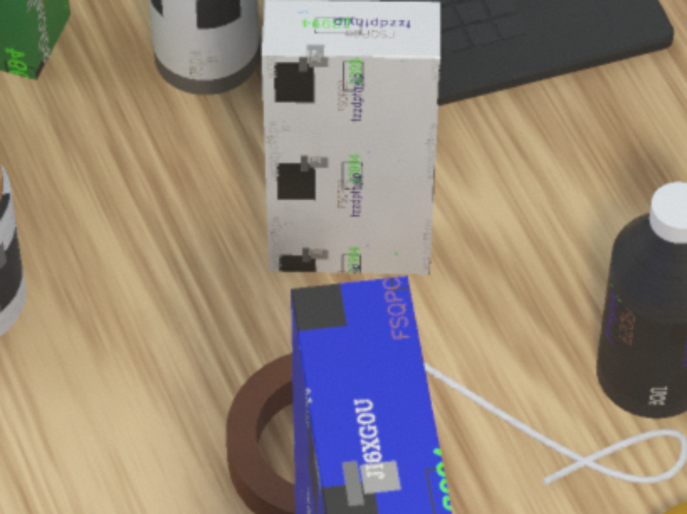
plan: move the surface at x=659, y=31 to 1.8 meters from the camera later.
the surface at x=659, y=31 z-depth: 1.7 meters
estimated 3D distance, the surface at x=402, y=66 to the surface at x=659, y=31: 0.3 meters
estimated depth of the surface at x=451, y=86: 1.7 meters
